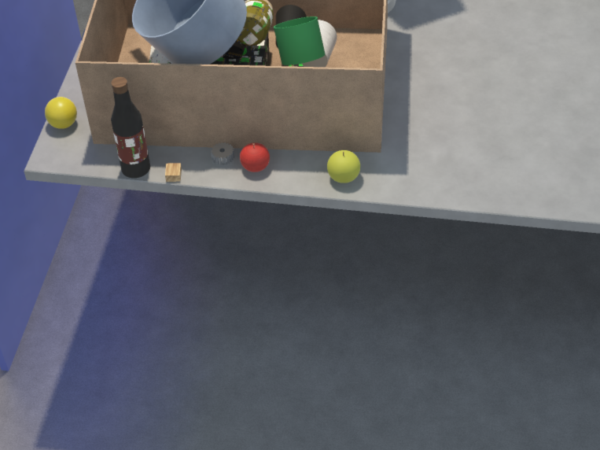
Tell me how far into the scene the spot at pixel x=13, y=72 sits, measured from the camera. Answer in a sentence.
The spot at pixel x=13, y=72 is at a depth of 2.89 m.
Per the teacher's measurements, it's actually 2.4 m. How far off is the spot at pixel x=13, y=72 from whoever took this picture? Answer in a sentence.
Relative to the camera, the spot at pixel x=13, y=72 sits at a depth of 2.4 m.
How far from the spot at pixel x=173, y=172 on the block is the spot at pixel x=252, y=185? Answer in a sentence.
The spot at pixel x=173, y=172 on the block and the spot at pixel x=252, y=185 are 0.14 m apart.
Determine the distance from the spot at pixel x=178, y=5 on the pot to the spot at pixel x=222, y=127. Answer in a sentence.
The Euclidean distance from the spot at pixel x=178, y=5 on the pot to the spot at pixel x=222, y=127 measures 0.23 m.
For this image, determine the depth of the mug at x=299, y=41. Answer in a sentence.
Along the camera's viewing axis, the mug at x=299, y=41 is 1.98 m out.
